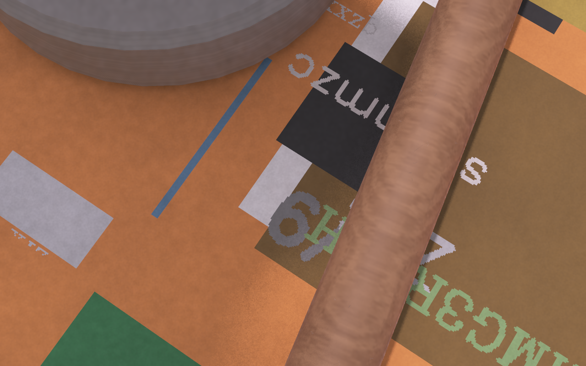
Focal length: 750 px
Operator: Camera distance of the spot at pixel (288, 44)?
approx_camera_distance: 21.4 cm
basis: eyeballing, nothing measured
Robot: 24.8 cm
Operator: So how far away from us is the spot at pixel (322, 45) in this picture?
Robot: 25.3 cm
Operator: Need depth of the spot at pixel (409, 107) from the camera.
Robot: 22.3 cm
